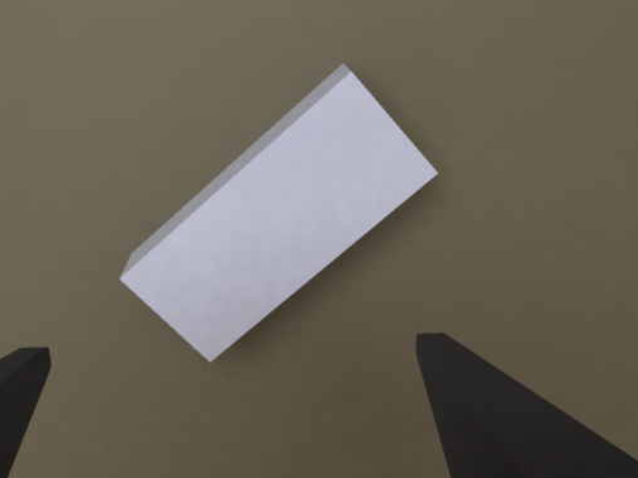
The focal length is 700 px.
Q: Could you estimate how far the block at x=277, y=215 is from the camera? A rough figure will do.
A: 21 centimetres
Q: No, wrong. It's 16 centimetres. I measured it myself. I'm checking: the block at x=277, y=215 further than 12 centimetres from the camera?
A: Yep
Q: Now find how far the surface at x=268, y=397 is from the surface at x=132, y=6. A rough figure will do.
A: 11 centimetres
